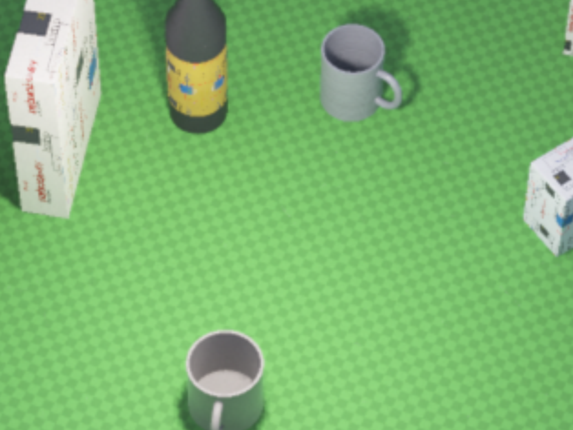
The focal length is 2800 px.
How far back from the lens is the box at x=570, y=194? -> 339 centimetres.
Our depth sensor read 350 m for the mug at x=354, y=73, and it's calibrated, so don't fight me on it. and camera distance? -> 350 m can't be right. It looks like about 352 centimetres.
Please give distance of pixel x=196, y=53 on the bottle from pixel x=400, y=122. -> 31 centimetres.
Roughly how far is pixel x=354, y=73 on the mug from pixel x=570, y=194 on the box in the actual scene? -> 33 centimetres.
